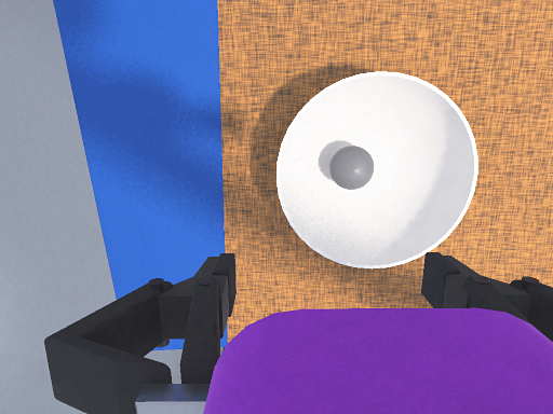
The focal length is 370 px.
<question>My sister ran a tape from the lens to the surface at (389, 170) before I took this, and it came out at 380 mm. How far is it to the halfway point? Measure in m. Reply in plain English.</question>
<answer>That comes to 0.19 meters.</answer>
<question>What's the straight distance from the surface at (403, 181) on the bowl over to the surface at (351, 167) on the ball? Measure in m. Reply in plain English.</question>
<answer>Straight line: 0.075 meters.</answer>
